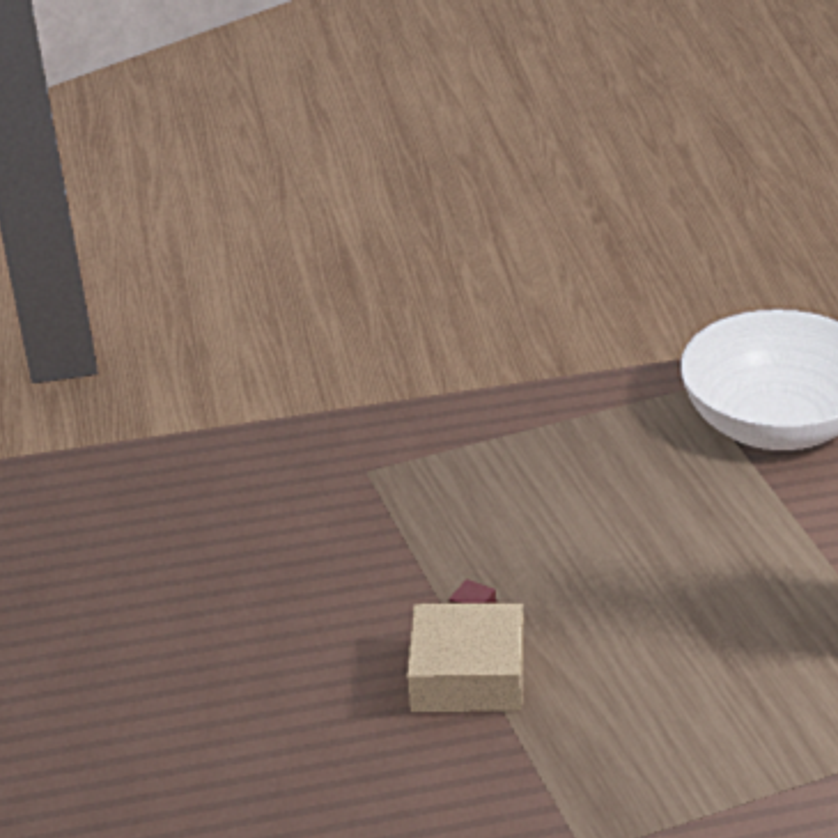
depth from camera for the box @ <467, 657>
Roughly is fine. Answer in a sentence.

It's roughly 6 ft from the lens.

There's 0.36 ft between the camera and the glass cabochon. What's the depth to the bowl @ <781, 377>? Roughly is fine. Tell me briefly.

Around 7 ft.

